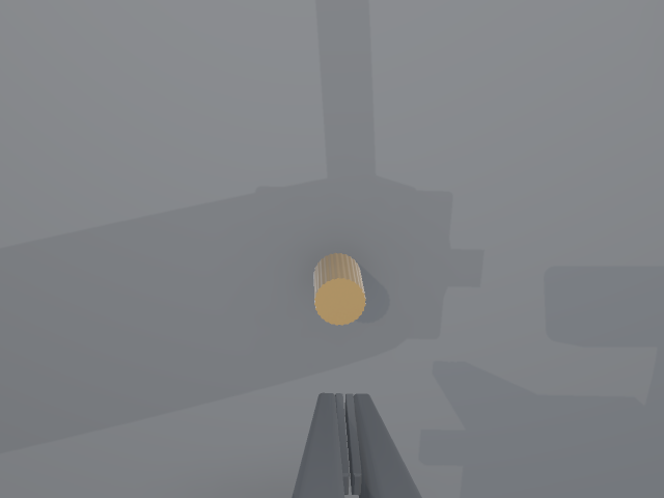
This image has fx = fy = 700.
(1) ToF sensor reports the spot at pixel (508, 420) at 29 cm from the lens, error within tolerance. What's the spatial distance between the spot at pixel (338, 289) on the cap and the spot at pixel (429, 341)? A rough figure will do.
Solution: 6 cm
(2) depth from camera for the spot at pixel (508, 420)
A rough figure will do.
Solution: 29 cm
